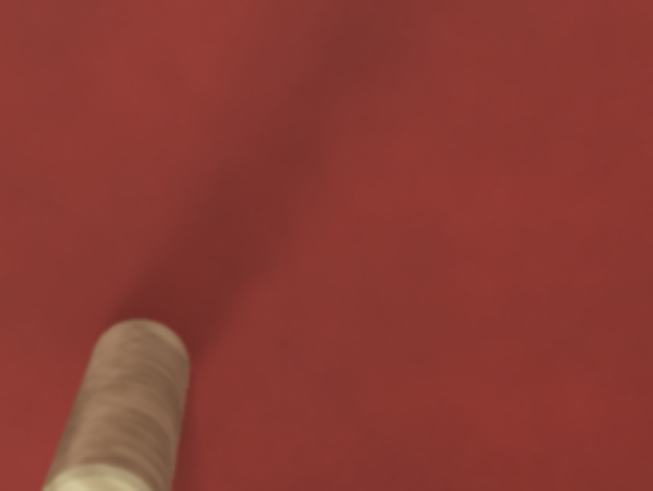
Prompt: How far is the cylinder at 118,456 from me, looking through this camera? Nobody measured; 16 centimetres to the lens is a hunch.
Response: Approximately 19.6 centimetres.

